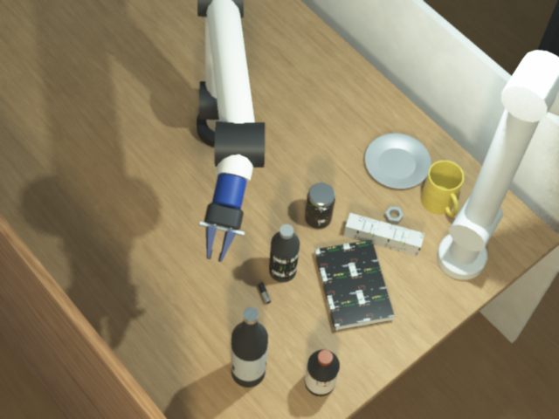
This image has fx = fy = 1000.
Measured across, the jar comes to 0.2 feet.
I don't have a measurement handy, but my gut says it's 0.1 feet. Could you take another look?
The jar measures 0.2 feet across.
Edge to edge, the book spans 0.5 feet.
